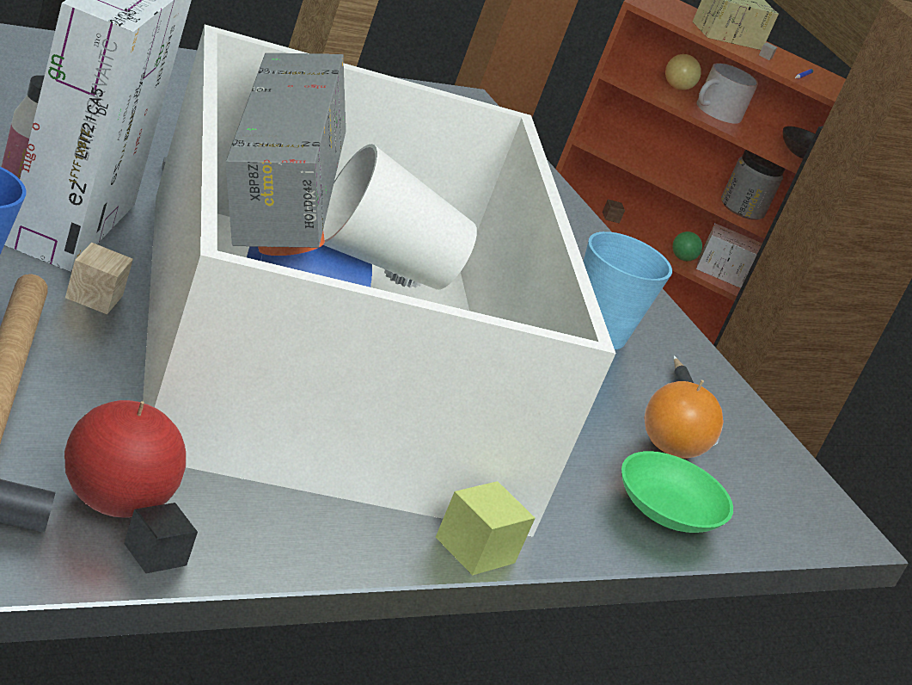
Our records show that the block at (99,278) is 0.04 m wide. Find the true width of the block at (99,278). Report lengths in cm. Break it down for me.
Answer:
True size ≈ 4.0 cm (as stated)
There's nothing to calculate: the width is 4.0 cm.
